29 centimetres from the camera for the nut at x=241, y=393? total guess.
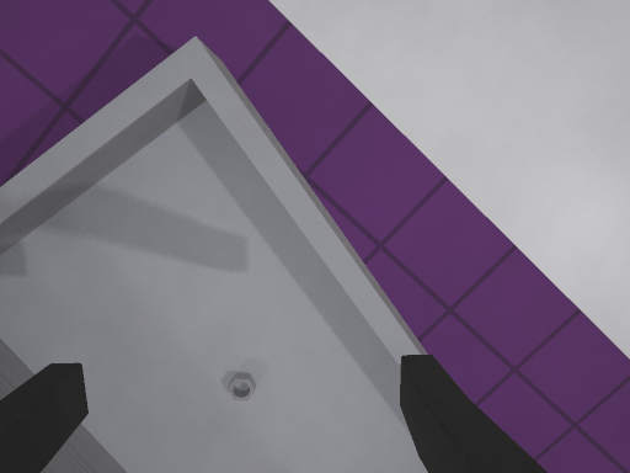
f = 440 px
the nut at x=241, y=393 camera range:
18 centimetres
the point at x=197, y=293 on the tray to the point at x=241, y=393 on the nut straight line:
5 centimetres
